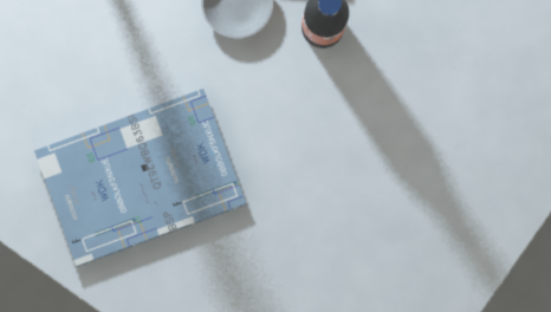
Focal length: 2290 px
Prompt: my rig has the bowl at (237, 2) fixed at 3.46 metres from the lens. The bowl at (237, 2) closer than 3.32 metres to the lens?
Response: Nope.

